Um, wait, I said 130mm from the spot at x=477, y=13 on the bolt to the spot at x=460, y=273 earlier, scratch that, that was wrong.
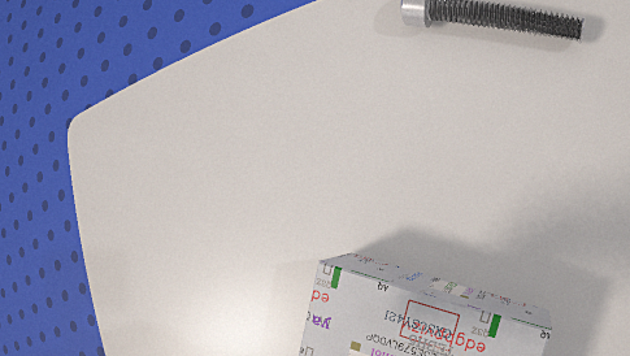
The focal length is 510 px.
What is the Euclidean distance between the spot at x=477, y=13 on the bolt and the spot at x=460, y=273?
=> The distance is about 110mm.
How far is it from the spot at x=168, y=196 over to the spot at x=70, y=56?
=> I get 138mm.
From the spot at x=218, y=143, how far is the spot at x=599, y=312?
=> ~198mm
